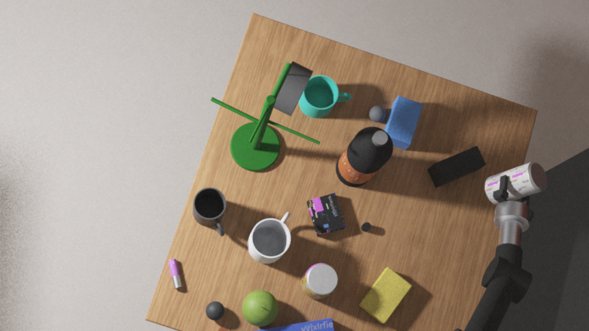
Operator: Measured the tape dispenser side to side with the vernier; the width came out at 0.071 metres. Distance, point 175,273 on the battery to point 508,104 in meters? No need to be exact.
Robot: 0.9
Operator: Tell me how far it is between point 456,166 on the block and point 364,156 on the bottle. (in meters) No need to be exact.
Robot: 0.3
